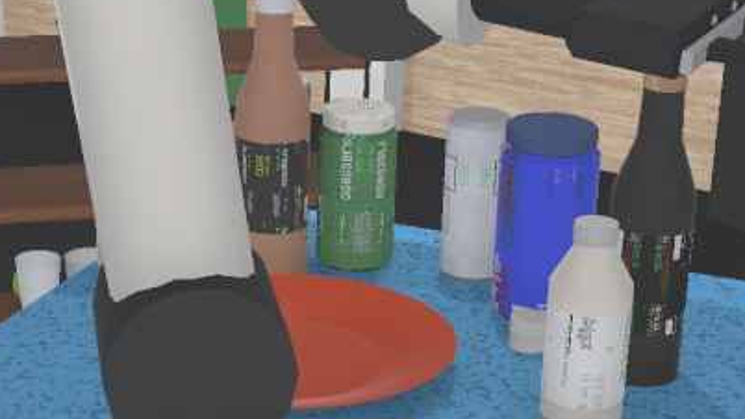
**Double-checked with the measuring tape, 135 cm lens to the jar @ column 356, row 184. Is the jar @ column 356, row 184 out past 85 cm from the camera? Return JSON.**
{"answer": true}

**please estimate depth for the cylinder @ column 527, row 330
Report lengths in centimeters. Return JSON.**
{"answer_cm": 125}

